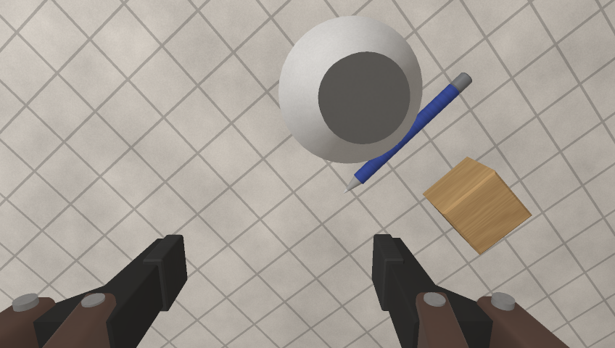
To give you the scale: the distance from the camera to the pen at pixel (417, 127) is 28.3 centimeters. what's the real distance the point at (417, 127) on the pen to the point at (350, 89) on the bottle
around 16.3 centimeters

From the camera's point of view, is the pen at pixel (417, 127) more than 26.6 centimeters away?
yep

